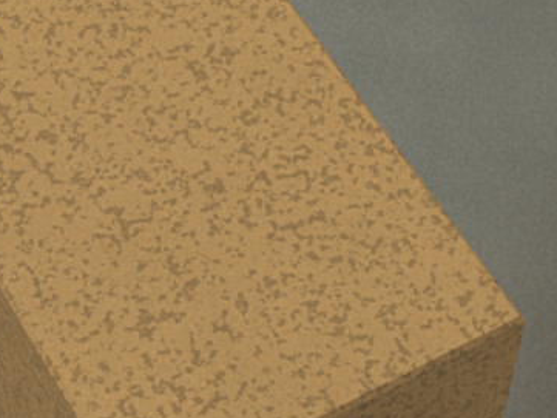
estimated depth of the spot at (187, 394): 0.303 metres
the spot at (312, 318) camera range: 0.31 metres
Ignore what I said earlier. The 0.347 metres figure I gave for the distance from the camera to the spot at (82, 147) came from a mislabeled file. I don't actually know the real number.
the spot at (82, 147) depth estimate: 0.327 metres
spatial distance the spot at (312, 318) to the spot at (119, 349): 0.029 metres
